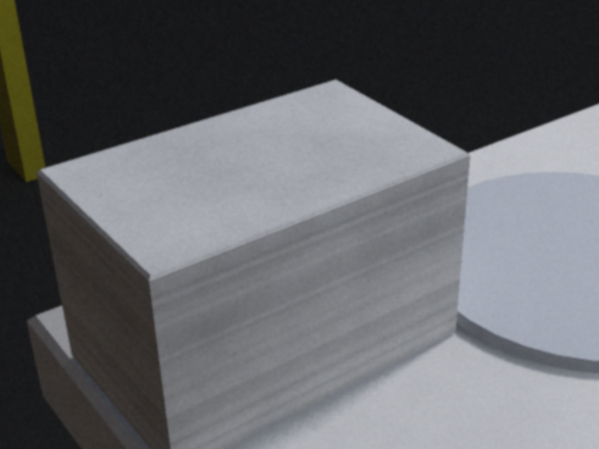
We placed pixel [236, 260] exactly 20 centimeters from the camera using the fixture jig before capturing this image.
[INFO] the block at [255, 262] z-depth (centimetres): 20.3
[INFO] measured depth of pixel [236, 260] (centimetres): 20
